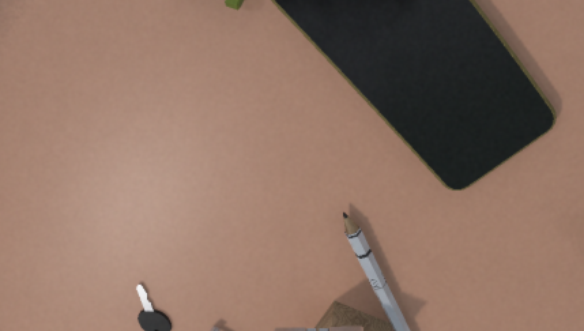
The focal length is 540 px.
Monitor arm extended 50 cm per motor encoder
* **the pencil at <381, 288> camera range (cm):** 32
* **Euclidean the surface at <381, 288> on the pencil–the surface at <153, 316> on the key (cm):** 17
